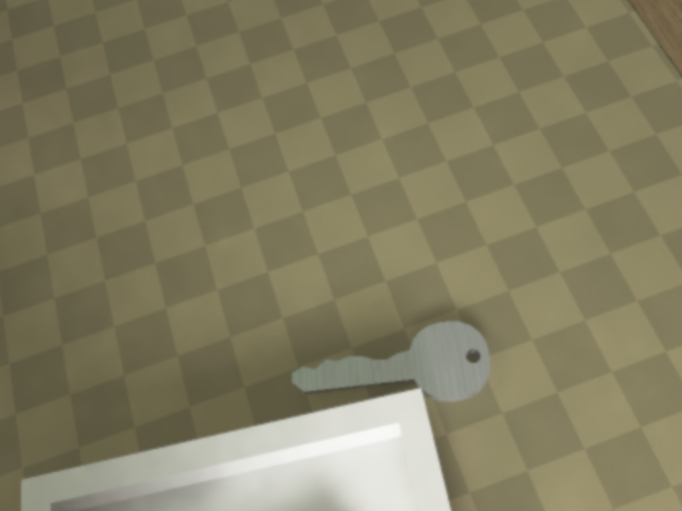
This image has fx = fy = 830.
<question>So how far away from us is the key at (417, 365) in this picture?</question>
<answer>Around 23 centimeters.</answer>
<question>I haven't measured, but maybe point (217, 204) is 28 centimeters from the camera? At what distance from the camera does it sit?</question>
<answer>The camera is 26 centimeters from point (217, 204).</answer>
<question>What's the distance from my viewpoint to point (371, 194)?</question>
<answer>It's roughly 26 centimeters from the lens.</answer>
